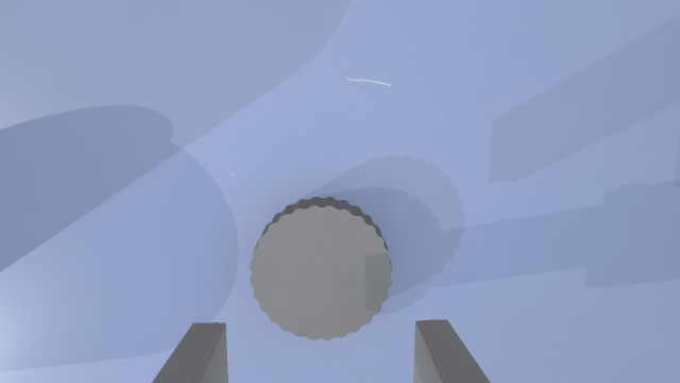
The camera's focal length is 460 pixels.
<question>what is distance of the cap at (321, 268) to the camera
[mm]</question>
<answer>164</answer>
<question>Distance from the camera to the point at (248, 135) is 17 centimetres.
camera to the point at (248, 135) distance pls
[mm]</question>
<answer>170</answer>
